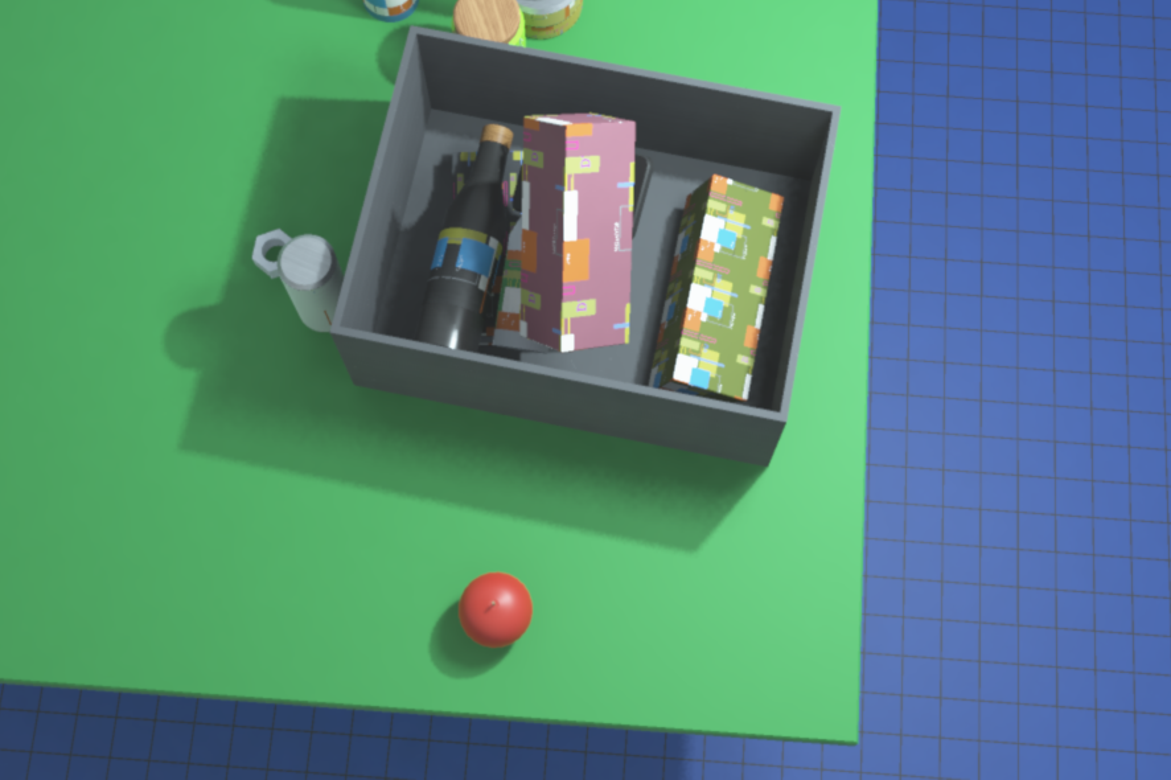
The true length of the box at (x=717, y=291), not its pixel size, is 0.21 metres.
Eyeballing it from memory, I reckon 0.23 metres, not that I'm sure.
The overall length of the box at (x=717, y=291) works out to 0.21 metres.
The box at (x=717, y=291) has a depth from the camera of 1.67 metres.
